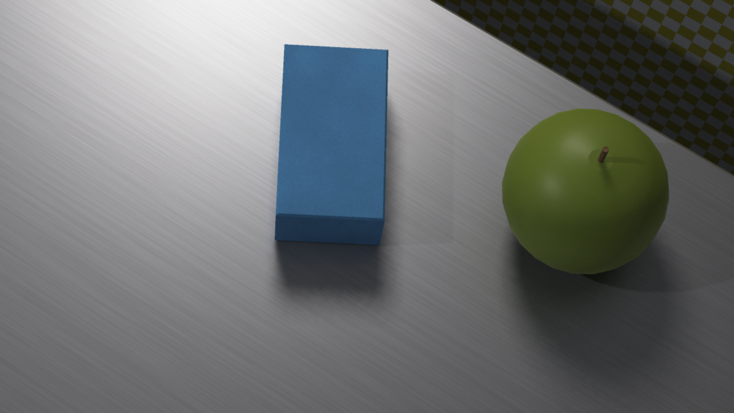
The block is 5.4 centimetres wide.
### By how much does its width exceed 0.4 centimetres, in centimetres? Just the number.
5

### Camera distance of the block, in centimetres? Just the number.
79

